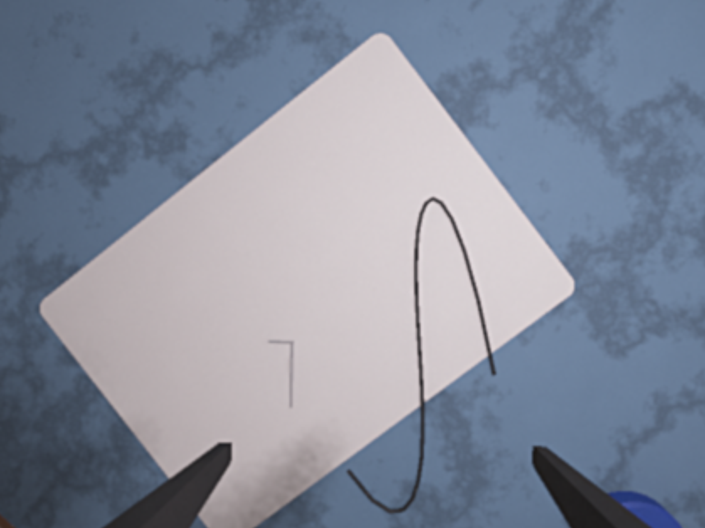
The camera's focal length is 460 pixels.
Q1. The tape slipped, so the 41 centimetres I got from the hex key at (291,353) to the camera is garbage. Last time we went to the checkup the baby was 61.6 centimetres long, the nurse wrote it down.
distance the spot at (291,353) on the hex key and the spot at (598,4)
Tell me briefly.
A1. Straight line: 38.8 centimetres.

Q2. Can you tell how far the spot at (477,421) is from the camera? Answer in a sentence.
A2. I'd say 39.2 centimetres.

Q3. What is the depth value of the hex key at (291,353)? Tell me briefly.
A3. About 40.3 centimetres.

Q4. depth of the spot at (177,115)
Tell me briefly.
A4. Roughly 40.6 centimetres.

